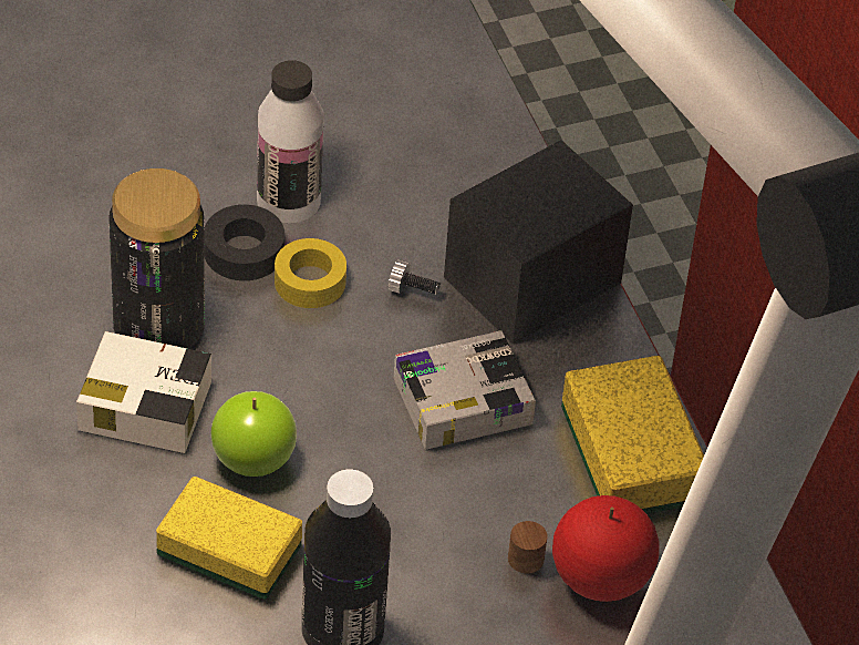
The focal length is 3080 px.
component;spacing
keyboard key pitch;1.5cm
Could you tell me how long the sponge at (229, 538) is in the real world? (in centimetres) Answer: 9 centimeters.
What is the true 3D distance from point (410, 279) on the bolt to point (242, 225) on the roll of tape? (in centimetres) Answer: 14 centimeters.
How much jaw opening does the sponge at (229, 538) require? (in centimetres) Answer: 6 centimeters.
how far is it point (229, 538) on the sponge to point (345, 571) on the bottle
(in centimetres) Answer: 13 centimeters.
